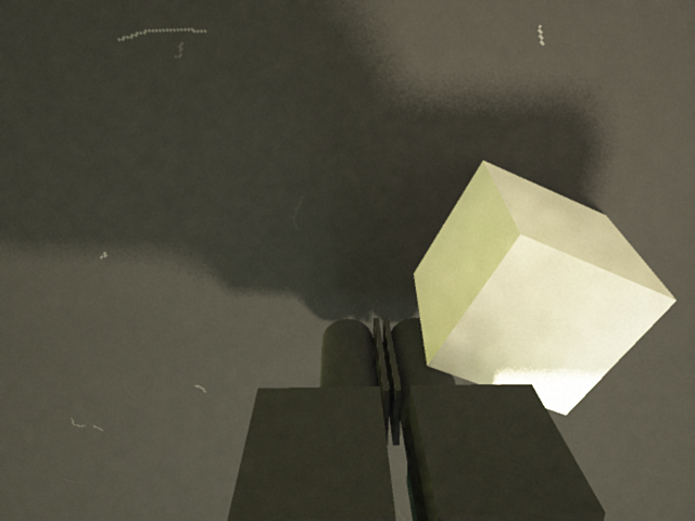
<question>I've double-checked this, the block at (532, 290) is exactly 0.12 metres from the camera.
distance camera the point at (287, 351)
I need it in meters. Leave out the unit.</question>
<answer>0.19</answer>
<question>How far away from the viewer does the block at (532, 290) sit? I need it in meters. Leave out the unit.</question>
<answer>0.12</answer>
